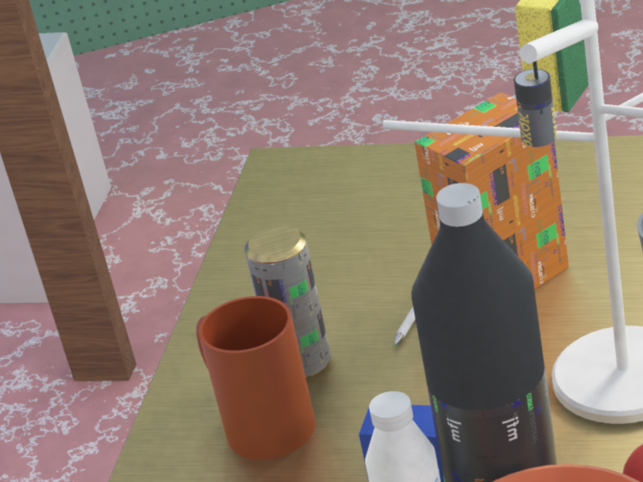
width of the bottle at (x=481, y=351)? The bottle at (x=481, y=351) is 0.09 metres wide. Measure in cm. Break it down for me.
Physical size = 9.0 cm (from the question)
There's nothing to calculate: the width is 9.0 cm.
